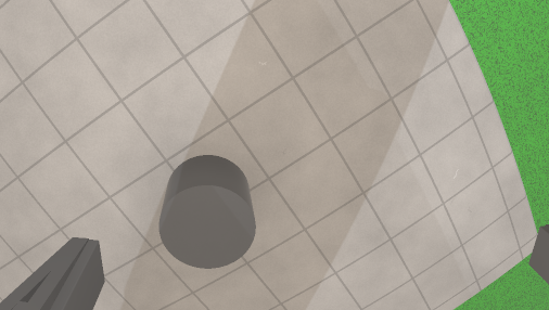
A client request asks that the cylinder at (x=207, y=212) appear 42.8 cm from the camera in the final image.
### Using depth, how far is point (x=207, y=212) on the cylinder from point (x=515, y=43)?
around 130.4 cm

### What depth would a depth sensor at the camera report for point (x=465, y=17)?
around 114 cm

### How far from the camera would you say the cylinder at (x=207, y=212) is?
around 19.6 cm

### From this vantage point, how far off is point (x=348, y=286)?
around 26.9 cm

